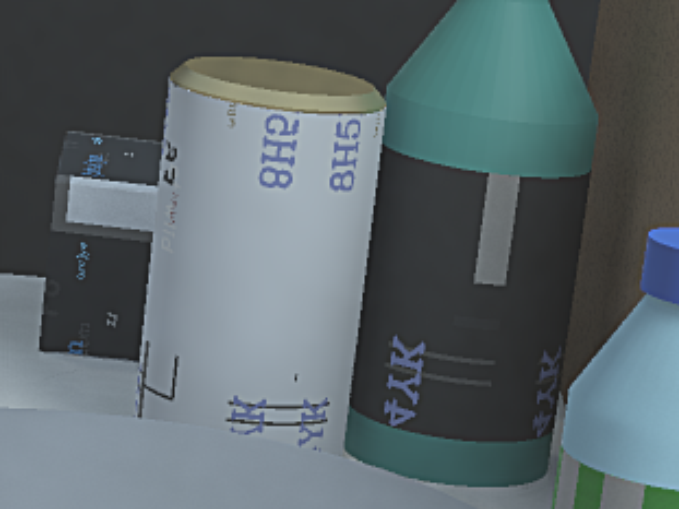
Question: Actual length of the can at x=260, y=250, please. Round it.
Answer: ~0.12 metres

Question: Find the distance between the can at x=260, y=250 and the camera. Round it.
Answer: ~0.94 metres

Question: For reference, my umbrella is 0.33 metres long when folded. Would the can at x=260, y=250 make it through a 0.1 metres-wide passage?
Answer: yes

